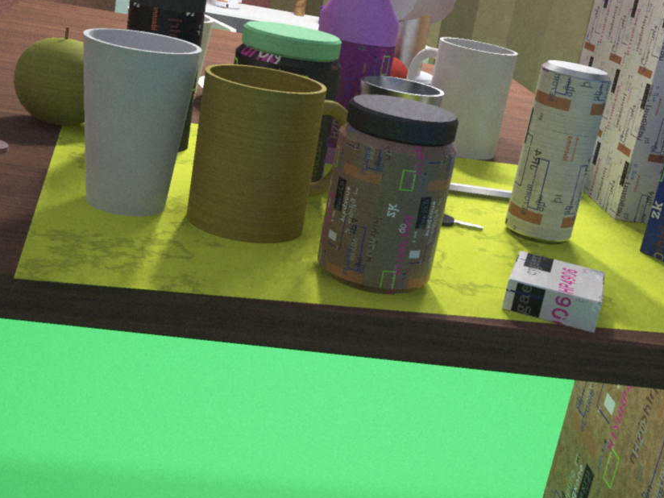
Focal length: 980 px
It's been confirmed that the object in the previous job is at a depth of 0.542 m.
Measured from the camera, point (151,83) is 0.616 m away.
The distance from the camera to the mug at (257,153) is 0.623 m.
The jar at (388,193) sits 0.57 m from the camera.
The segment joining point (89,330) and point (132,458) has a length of 0.545 m.
